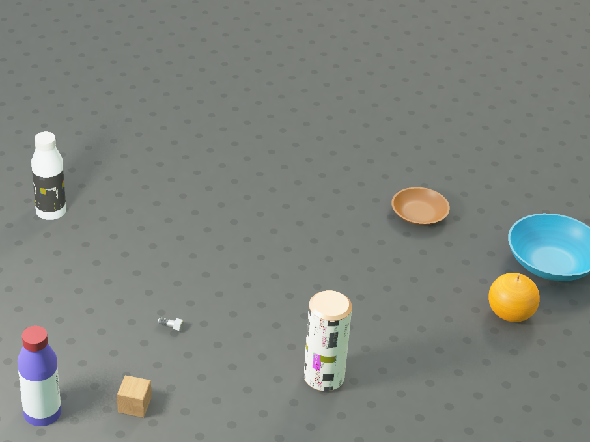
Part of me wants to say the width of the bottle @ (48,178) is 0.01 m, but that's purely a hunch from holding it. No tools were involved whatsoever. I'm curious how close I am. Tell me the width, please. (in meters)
0.05
